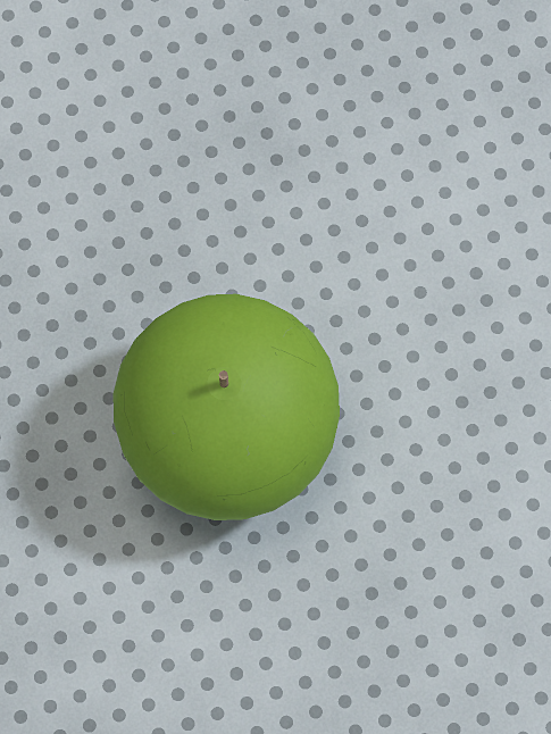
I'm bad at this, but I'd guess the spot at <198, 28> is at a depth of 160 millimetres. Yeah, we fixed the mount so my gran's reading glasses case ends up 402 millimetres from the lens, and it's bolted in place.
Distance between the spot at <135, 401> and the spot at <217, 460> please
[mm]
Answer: 30
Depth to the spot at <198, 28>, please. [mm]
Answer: 677
